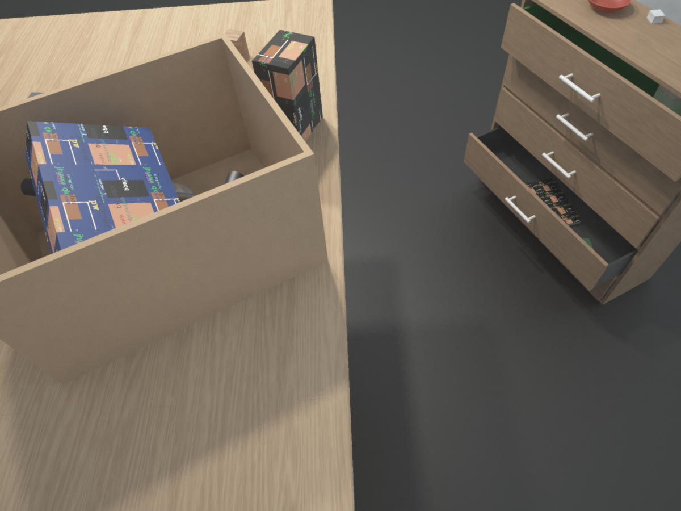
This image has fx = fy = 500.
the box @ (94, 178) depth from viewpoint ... 24 inches.
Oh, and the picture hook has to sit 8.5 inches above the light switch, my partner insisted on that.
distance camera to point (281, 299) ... 29 inches.
